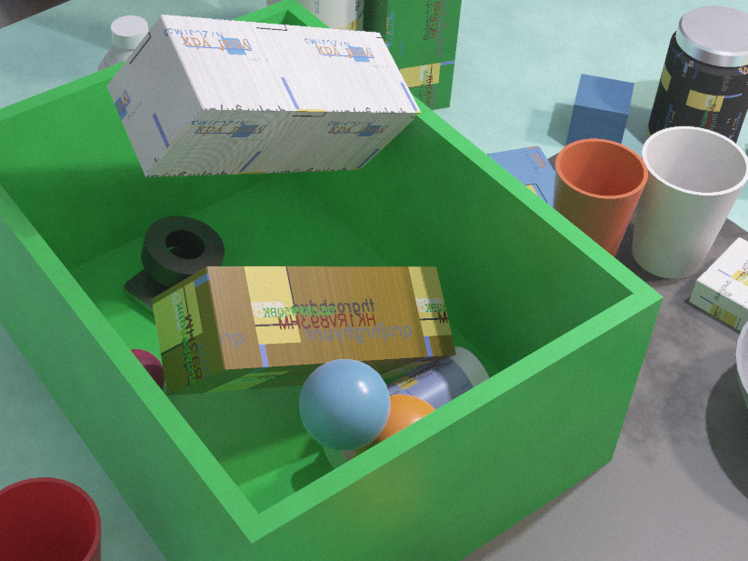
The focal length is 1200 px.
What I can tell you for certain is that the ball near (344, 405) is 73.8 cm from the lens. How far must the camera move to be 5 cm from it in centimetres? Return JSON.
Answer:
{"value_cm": 68.8}
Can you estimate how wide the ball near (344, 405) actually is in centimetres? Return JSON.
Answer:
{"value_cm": 5.7}
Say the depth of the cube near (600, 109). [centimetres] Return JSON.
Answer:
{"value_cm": 109}
